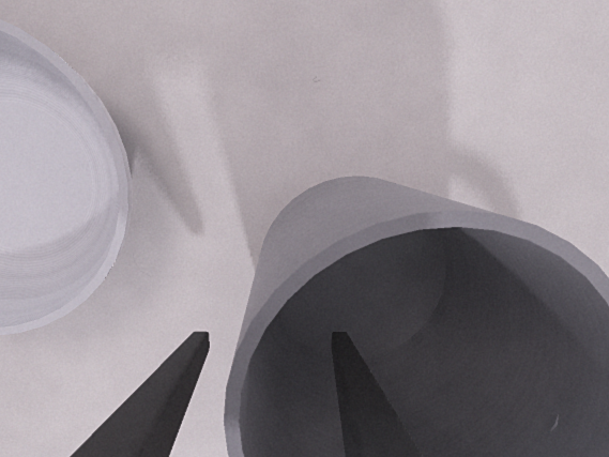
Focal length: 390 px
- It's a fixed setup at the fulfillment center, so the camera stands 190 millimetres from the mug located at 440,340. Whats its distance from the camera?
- 190 millimetres.
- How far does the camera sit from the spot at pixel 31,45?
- 145 millimetres.
